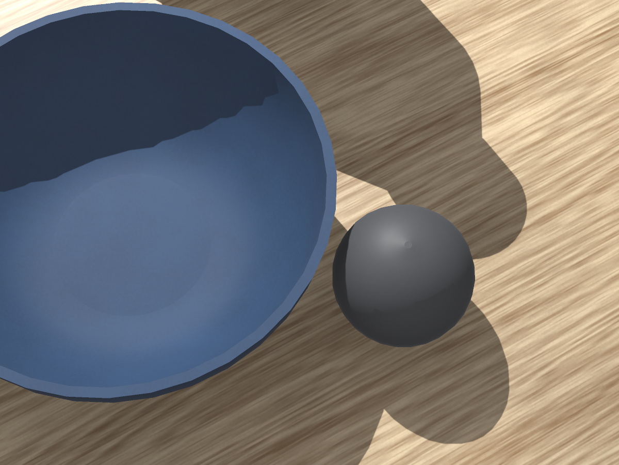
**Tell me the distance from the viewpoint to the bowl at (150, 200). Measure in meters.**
0.395m

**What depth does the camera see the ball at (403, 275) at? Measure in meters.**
0.343m

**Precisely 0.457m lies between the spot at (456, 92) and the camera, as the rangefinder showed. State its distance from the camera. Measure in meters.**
0.457m

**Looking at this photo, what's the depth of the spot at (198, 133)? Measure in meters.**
0.437m

